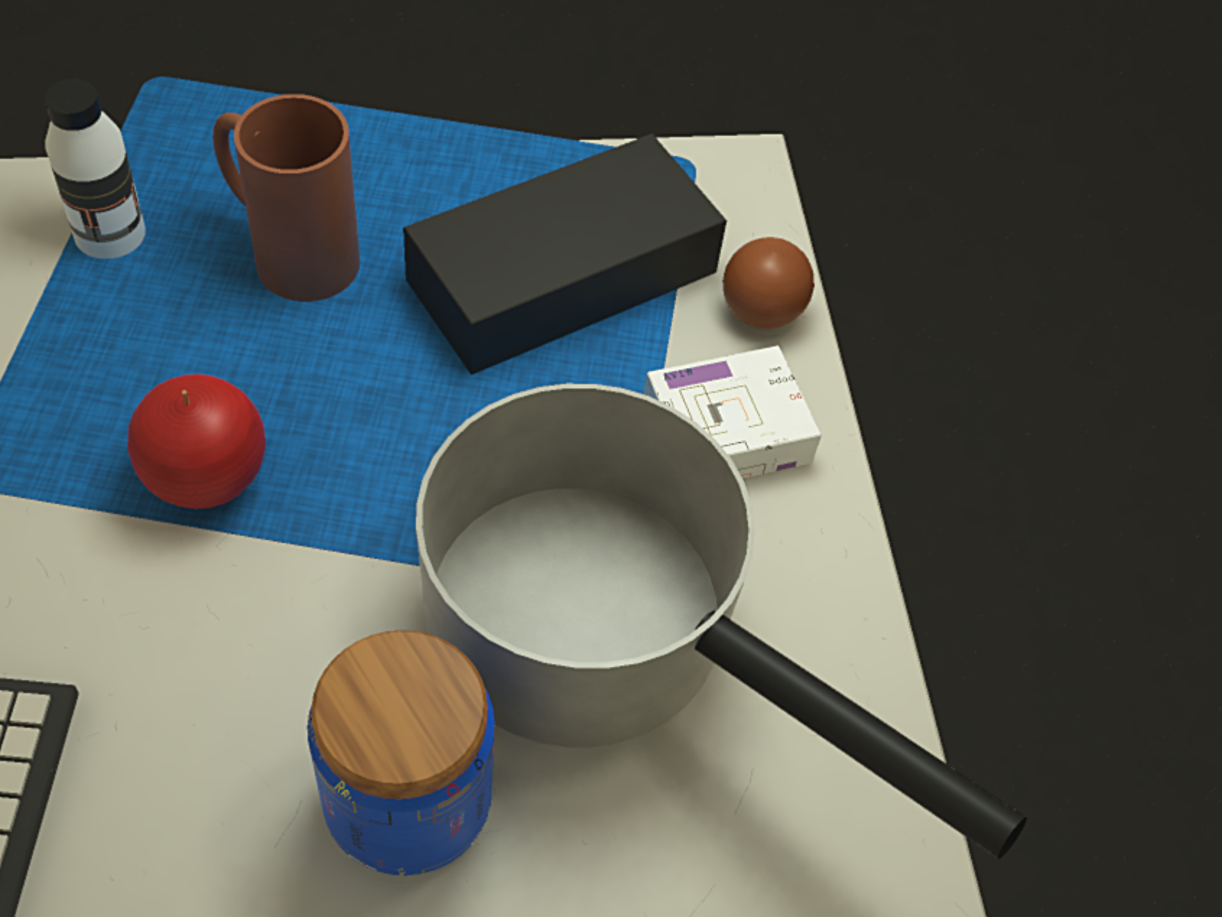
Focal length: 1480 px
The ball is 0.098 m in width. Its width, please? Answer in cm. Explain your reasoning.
Real size = 9.8 cm (as stated)
Answer: 9.8 cm
